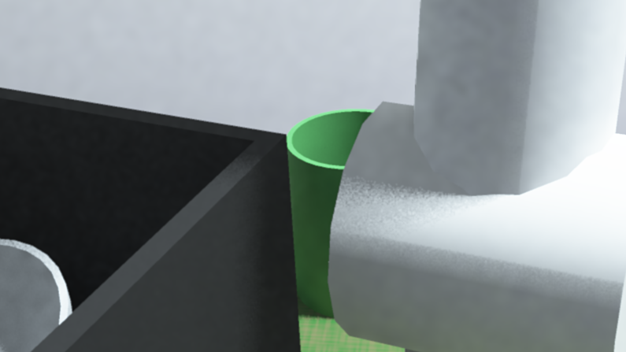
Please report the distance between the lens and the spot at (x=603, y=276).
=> about 34.8 centimetres
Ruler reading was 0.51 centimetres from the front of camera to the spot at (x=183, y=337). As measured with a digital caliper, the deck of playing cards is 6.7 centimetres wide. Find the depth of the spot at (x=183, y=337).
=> That 0.51 centimetres doesn't fit this picture. I'd estimate 36.1 centimetres.
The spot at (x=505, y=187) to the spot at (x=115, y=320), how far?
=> about 14.1 centimetres
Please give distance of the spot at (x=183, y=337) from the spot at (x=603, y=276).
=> about 14.5 centimetres
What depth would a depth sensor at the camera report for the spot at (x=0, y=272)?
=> about 44 centimetres
